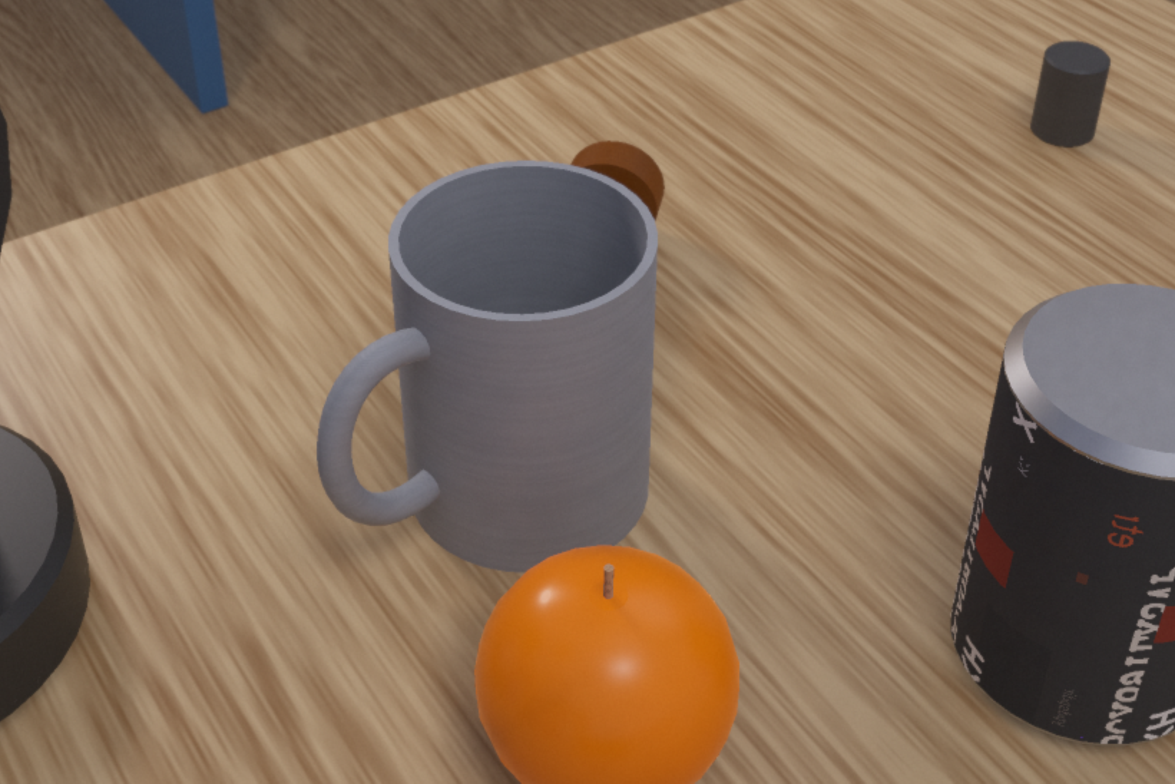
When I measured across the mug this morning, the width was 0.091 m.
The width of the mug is 0.091 m.
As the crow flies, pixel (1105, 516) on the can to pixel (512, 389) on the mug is 0.161 m.
